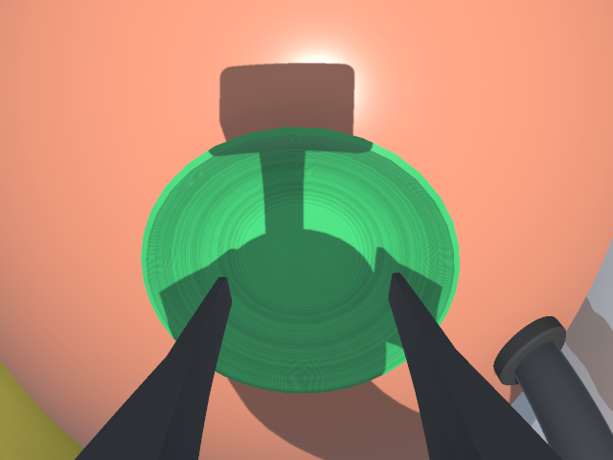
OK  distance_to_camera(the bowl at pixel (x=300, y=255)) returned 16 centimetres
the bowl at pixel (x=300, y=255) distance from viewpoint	16 centimetres
